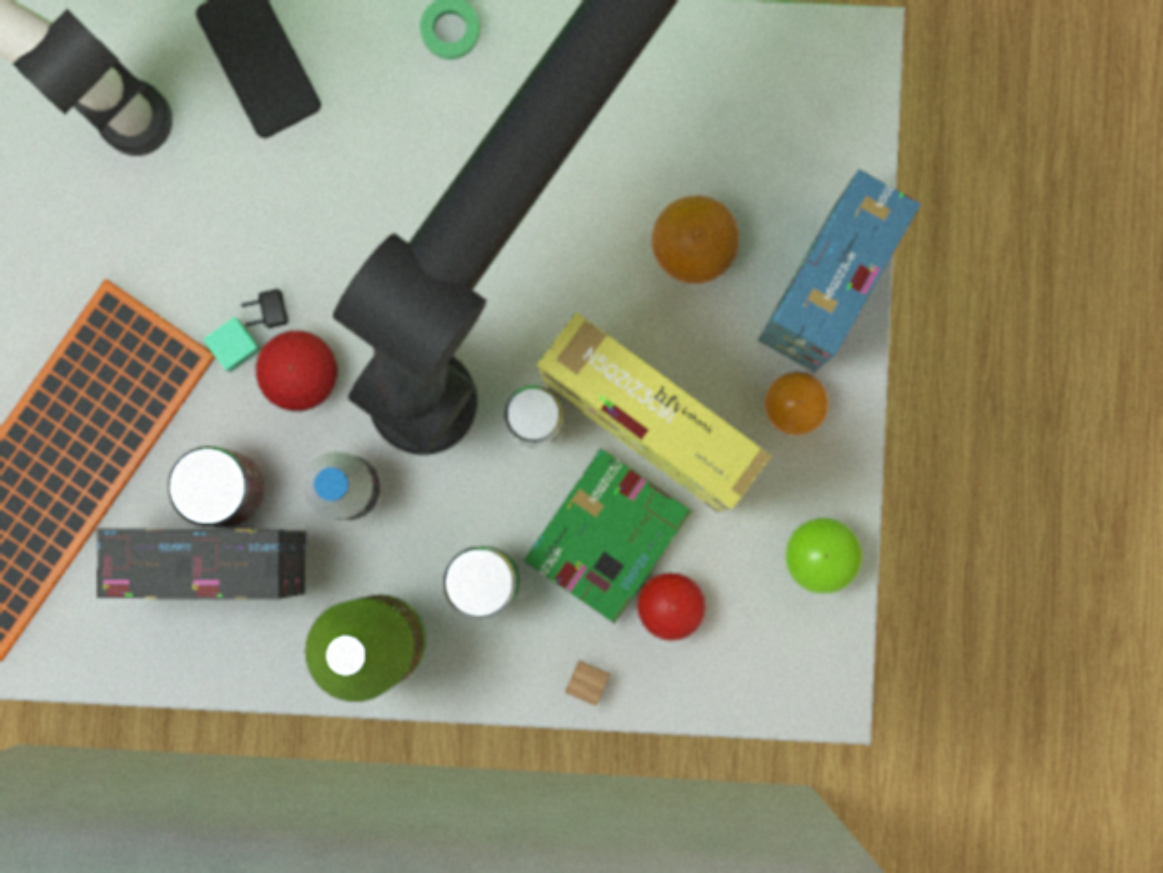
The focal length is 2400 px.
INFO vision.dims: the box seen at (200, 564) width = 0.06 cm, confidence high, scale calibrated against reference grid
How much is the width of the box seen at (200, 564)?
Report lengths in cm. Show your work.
0.06 cm can't be right, so I'll go by the picture.
Distance: about 211.2 cm
Endpoints: (200, 530), (200, 597)
Size in the image = 597 - 530 = 67 px
Actual size = distance * size in the image / focal length = 211.2 * 67 / 2400 = 5.9 cm
